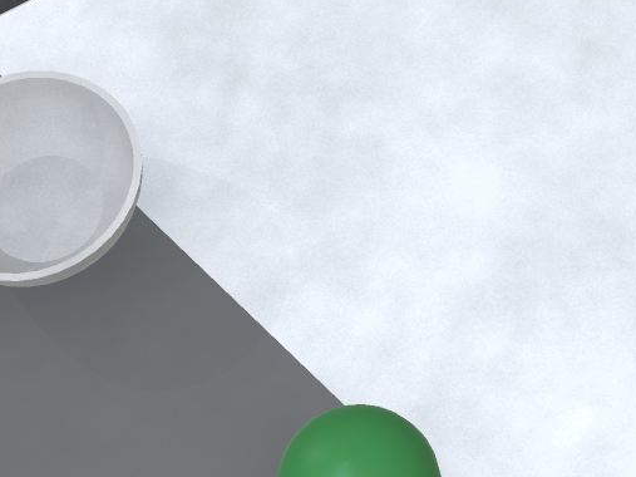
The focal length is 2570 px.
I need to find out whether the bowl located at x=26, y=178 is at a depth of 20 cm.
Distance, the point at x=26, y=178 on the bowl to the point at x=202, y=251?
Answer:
7.6 cm
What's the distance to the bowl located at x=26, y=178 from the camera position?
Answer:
98.5 cm
